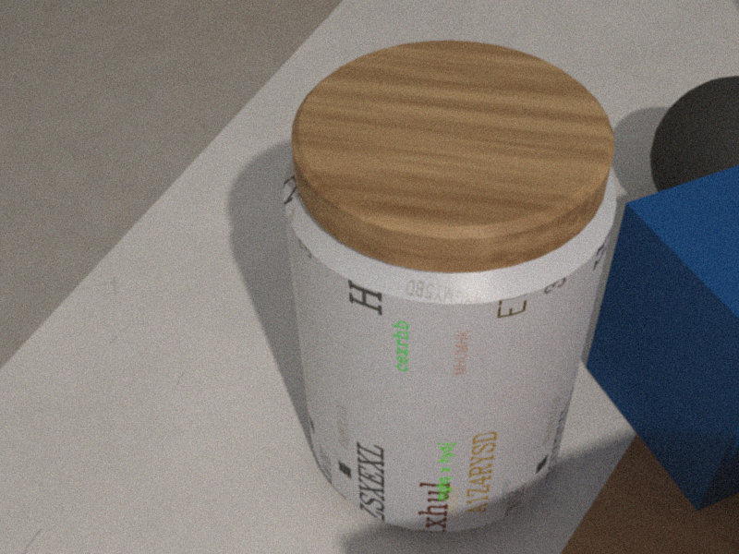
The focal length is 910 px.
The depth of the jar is 0.22 m.
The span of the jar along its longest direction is 0.15 m.
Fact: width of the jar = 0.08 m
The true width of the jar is 0.08 m.
